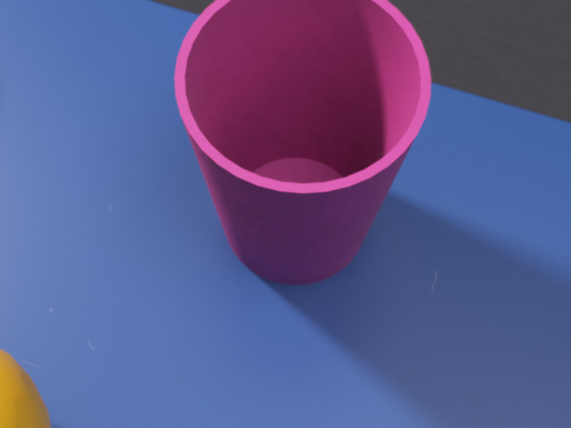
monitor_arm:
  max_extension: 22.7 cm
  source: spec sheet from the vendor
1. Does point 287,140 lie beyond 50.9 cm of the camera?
no
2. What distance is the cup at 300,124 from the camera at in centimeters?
Relative to the camera, the cup at 300,124 sits at a depth of 43.3 cm.
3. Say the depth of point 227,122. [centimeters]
The distance between the lens and point 227,122 is 40.9 cm.
